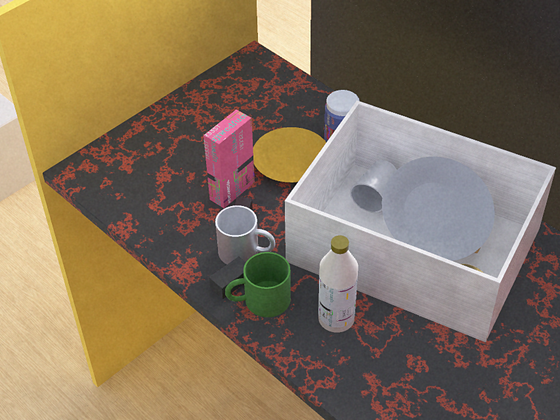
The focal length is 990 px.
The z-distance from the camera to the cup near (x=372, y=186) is 1.9 m.
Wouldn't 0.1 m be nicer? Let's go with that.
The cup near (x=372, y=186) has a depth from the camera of 1.9 m.
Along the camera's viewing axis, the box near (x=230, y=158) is 1.9 m out.
